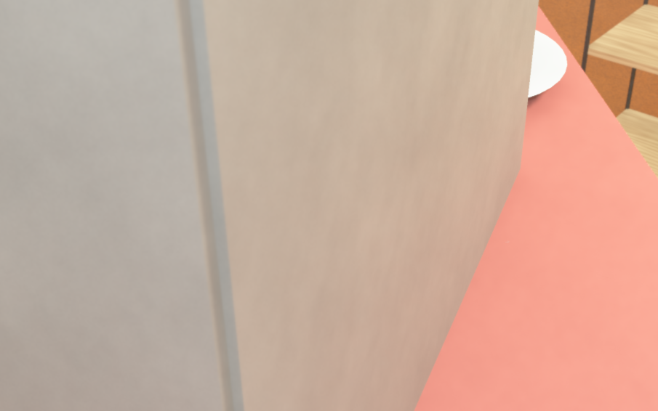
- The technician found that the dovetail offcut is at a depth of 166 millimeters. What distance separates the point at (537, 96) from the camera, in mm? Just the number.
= 838
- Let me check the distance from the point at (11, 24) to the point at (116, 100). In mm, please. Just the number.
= 31
